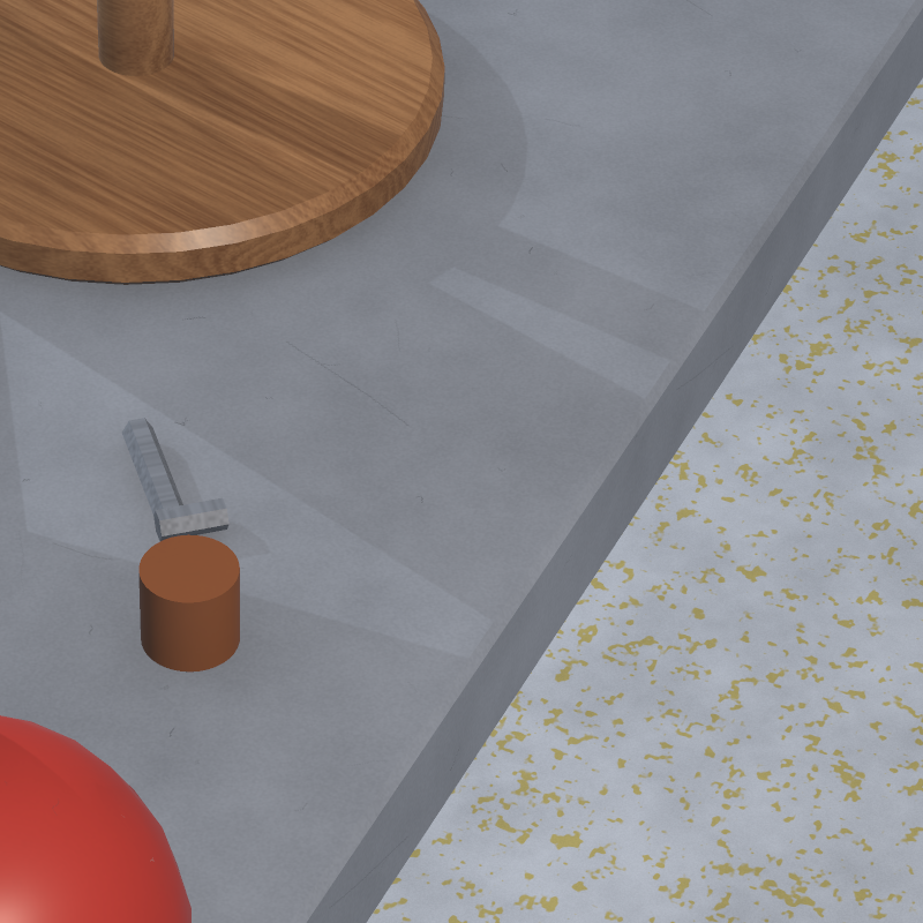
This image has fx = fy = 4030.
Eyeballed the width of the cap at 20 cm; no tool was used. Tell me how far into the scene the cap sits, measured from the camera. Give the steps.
Real span: about 2.0 cm
Opposite edges: (140, 603), (239, 603)
Apparent span = 239 - 140 = 99 px
Depth = focal length * real span / apparent span = 4030 * 2.0 / 99 = 81.4 cm
